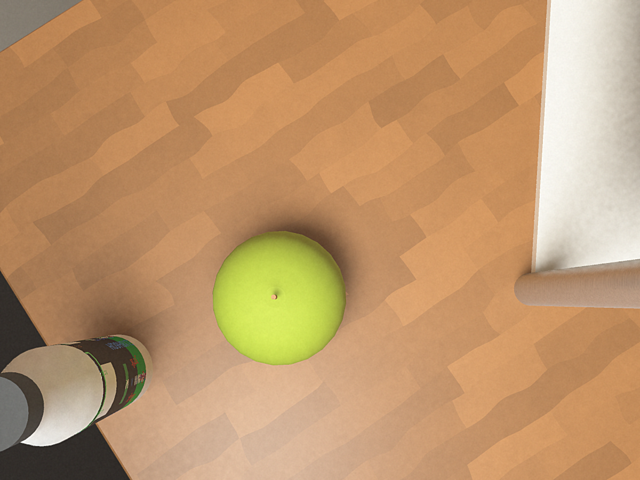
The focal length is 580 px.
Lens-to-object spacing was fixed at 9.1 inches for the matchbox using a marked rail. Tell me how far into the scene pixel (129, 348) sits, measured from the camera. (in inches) 13.6 inches
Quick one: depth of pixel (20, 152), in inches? 15.2 inches
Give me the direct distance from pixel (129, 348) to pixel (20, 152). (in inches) 6.2 inches
